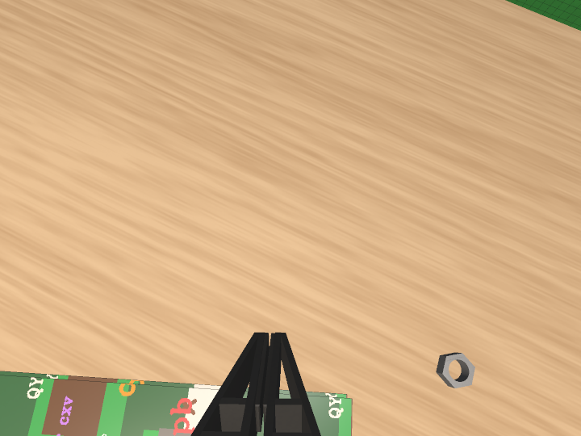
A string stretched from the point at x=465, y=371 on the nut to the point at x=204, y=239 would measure 5.1 in.
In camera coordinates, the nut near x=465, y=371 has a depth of 6.3 in.
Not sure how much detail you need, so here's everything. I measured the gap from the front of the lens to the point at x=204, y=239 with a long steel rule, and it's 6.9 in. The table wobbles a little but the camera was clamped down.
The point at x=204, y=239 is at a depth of 6.9 in.
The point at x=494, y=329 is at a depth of 6.7 in.
